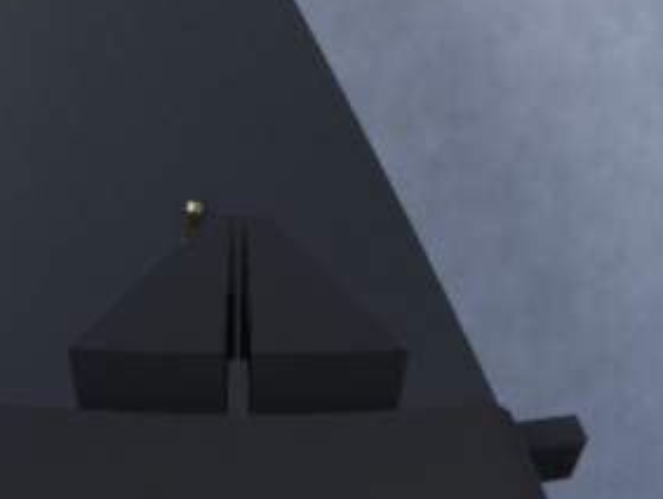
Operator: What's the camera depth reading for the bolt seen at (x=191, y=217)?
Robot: approx. 14.4 inches
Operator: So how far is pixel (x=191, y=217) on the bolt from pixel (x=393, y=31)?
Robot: approx. 36 inches
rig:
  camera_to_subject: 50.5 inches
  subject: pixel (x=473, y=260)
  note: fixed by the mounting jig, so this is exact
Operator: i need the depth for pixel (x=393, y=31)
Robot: approx. 46.6 inches
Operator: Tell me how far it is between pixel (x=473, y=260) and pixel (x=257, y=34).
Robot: approx. 38.4 inches
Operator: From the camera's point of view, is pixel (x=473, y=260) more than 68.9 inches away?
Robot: no
